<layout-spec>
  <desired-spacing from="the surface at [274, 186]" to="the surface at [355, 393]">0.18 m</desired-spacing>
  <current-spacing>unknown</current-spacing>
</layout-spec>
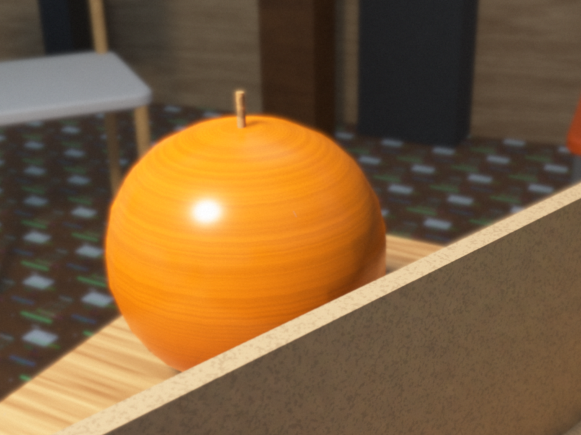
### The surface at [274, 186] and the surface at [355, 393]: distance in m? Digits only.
0.076

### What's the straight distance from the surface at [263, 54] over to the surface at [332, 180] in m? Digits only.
2.484

